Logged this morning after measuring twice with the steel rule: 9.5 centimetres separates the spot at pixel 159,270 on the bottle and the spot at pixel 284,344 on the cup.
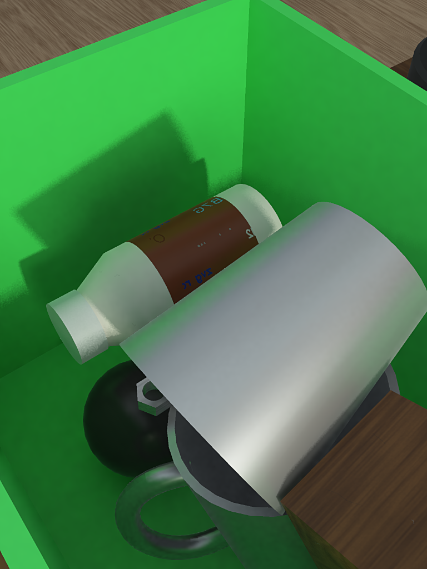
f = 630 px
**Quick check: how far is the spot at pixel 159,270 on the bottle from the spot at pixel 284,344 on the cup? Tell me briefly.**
Straight line: 9.5 centimetres.

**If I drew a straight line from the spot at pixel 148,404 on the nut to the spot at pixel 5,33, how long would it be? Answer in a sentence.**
I get 199.8 centimetres.

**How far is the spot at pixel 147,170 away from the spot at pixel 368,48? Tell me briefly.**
Straight line: 178.9 centimetres.

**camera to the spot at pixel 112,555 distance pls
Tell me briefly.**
Depth: 27 centimetres.

